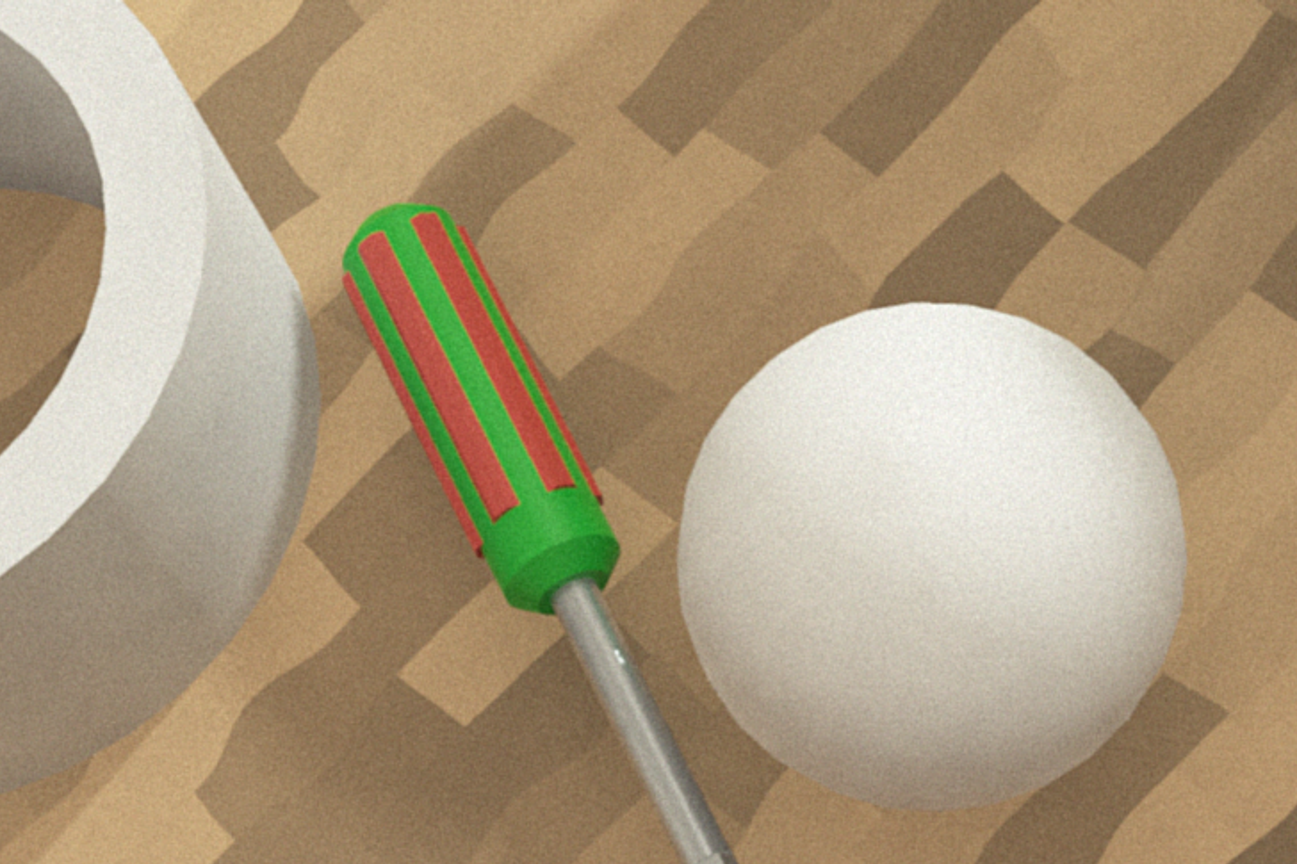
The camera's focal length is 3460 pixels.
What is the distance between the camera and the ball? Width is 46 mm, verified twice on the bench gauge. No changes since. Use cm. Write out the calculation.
Physical size = 4.6 cm, as given
Edges: (752, 735), (1111, 376)
Size in the image = √((1111 − 752)² + (735 − 376)²) = 508 px
Distance = focal length × physical size ÷ size in the image = 3460 × 4.6 ÷ 508 = 31.3 cm
